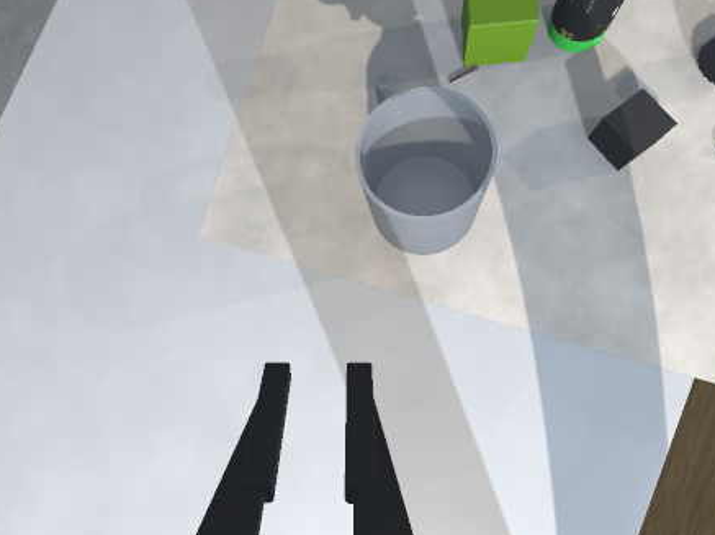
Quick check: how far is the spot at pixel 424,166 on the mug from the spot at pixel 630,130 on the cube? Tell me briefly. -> Approximately 6 inches.
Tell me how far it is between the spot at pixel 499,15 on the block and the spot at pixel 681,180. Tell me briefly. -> Looks like 7.5 inches.
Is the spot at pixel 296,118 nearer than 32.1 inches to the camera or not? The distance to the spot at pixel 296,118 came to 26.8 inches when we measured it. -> Yes.
